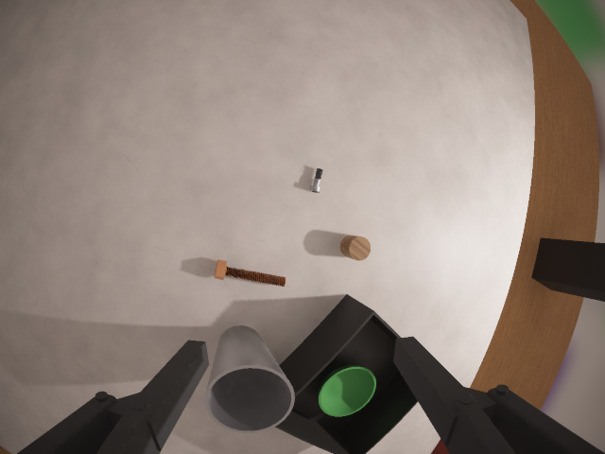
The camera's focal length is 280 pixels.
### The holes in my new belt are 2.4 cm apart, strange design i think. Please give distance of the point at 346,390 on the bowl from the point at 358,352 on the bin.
6.1 cm

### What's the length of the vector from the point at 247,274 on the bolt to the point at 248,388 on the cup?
12.6 cm

